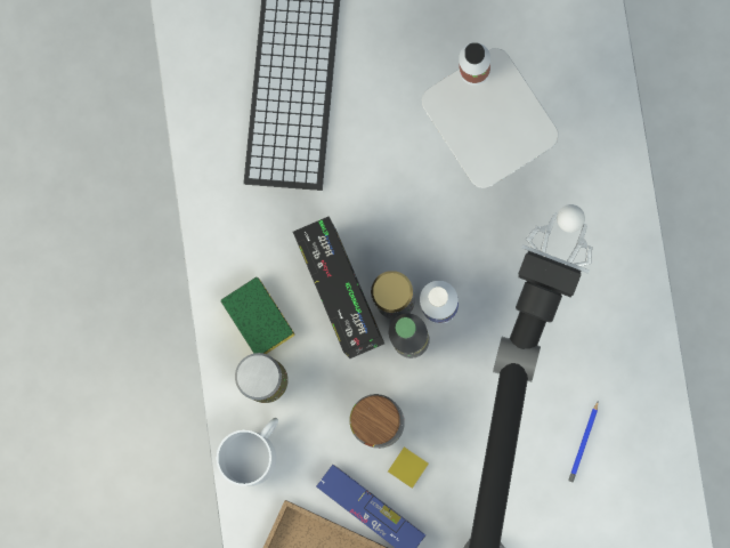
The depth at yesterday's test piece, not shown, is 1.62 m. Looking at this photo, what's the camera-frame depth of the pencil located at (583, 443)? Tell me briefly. The pencil located at (583, 443) sits 3.04 m from the camera.
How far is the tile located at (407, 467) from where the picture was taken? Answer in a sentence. The camera sees the tile located at (407, 467) at a depth of 3.05 m.
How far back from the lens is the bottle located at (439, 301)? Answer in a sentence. Relative to the camera, the bottle located at (439, 301) sits at a depth of 2.95 m.
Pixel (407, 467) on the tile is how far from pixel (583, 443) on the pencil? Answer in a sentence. The Euclidean distance from pixel (583, 443) on the pencil to pixel (407, 467) on the tile measures 0.28 m.
